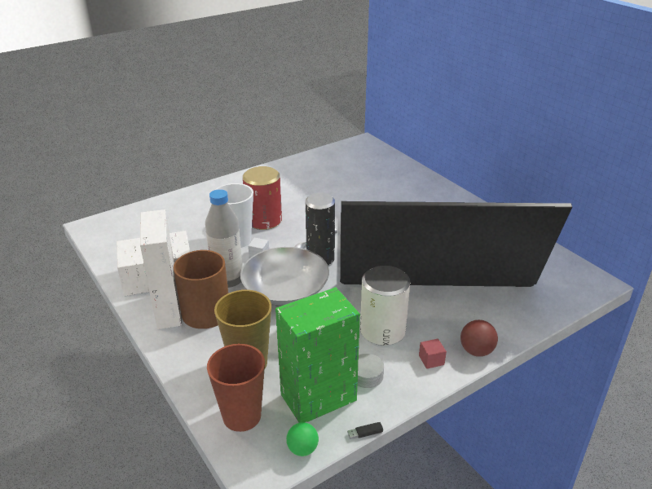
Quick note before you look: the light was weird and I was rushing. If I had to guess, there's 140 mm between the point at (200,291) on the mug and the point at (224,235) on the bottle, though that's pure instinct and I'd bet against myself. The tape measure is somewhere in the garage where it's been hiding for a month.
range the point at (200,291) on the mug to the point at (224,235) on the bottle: 117 mm
